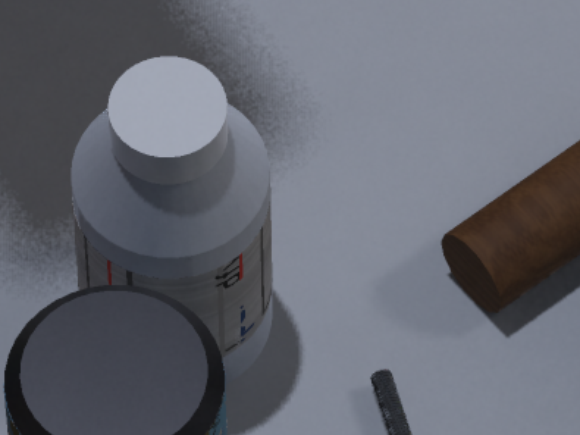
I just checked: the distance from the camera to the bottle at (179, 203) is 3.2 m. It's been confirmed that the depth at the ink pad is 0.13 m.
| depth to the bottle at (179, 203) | 3.2 m |
